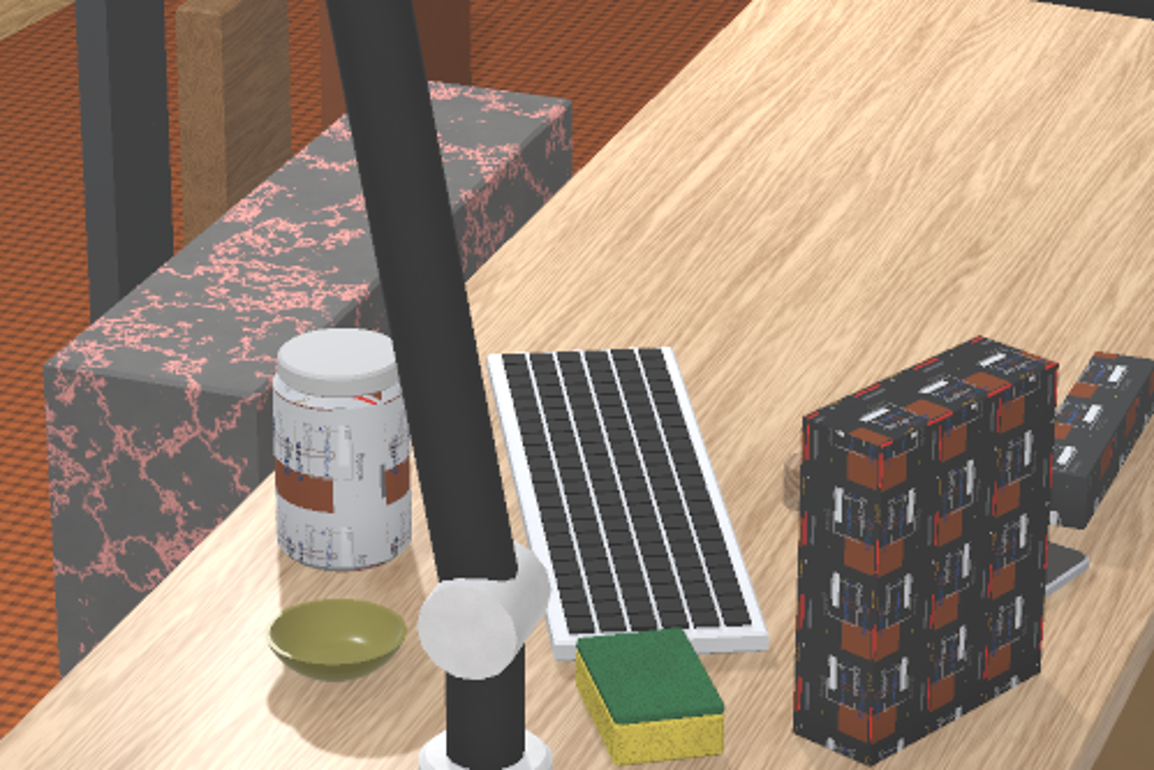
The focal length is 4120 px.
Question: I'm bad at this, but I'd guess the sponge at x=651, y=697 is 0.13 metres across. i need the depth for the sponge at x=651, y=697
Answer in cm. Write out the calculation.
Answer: True size ≈ 7.7 cm
Edge pixels: (585, 703), (716, 689)
Size in the image = √((716 - 585)² + (703 - 689)²) = 132 px
Depth = focal length × true size / size in the image = 4120 × 7.7 / 132 = 240.3 cm
